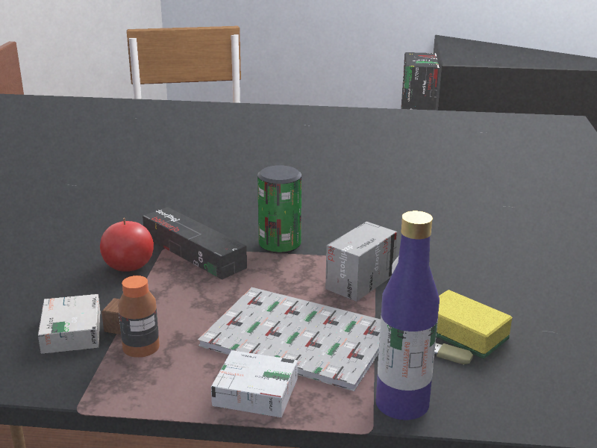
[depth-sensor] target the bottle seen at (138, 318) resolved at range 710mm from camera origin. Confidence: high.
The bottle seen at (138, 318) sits 710mm from the camera.
